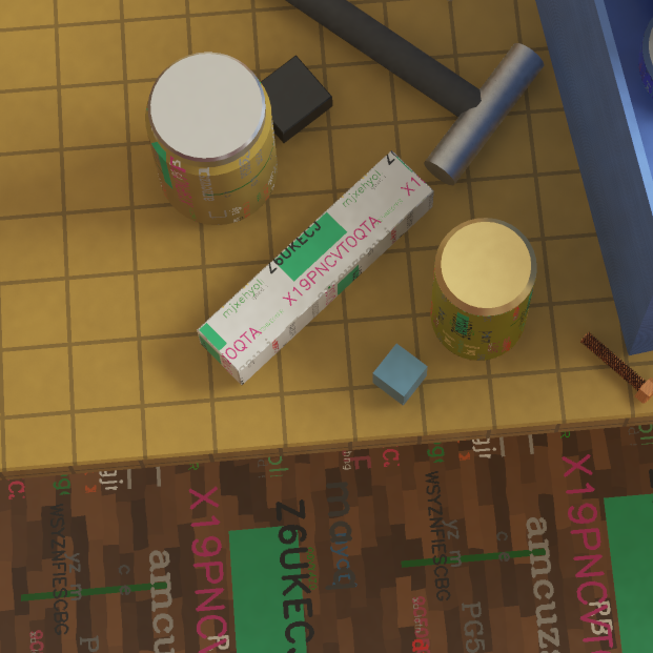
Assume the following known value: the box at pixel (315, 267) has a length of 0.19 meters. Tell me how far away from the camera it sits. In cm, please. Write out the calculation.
Physical span ≈ 19.0 cm, as given
Edge pixels: (217, 359), (416, 173)
Apparent span = √((416 - 217)² + (359 - 173)²) = 272 px
Focal length ≈ 2370 px
Distance from the camera = focal length × physical span / apparent span = 2370 × 19.0 / 272 = 165.6 cm
